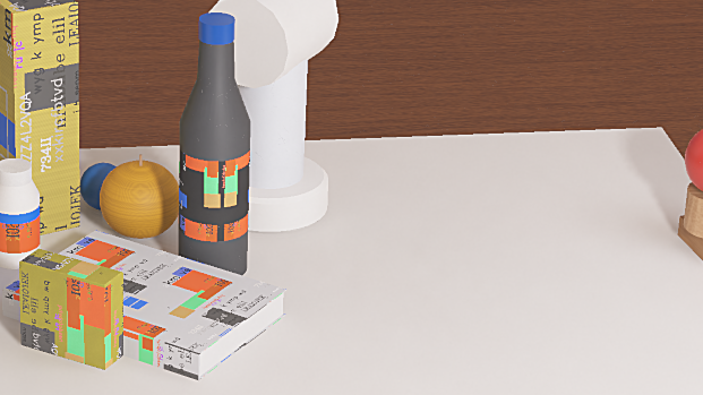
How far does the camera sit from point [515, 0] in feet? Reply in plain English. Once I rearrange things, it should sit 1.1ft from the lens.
Around 15.6ft.
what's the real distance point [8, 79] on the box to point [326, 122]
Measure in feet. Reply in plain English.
6.8ft or so.
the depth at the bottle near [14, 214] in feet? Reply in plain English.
That's 7.1ft.
